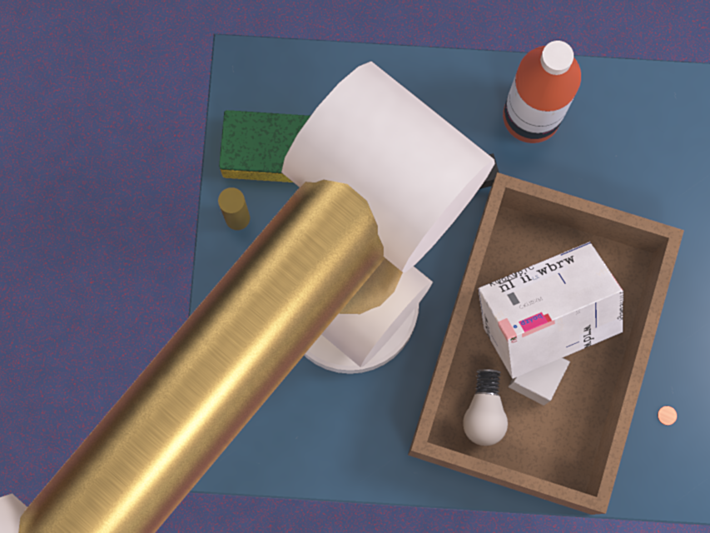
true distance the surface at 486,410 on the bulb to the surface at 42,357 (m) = 1.2
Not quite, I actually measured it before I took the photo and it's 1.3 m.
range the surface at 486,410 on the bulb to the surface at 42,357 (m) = 1.3
